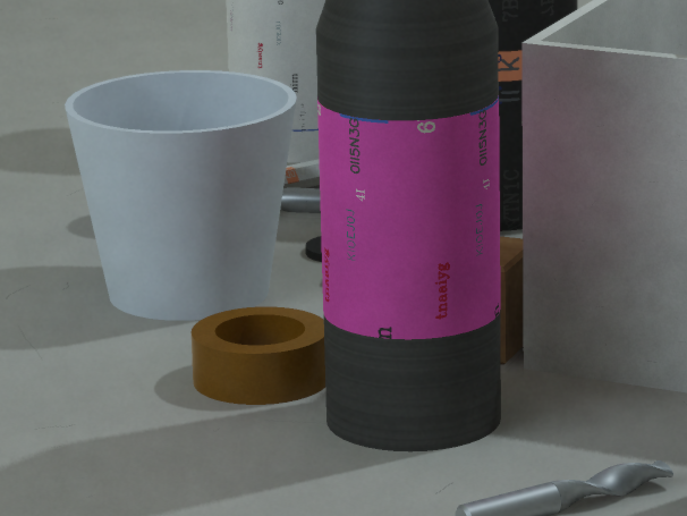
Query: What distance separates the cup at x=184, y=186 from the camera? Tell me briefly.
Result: About 1.15 meters.
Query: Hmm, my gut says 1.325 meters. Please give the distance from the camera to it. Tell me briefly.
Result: I'd estimate 1.15 meters.
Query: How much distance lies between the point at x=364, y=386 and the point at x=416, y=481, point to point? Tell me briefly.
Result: roughly 0.041 meters
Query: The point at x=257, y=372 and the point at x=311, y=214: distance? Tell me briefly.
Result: Straight line: 0.216 meters.
